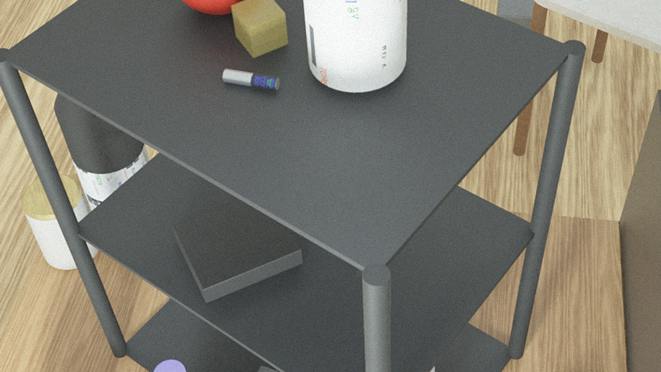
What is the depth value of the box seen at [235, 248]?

909mm.

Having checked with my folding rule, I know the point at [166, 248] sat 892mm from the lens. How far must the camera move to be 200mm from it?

692mm.

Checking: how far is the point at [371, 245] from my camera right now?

608mm.

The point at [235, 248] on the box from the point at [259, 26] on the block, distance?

233mm.

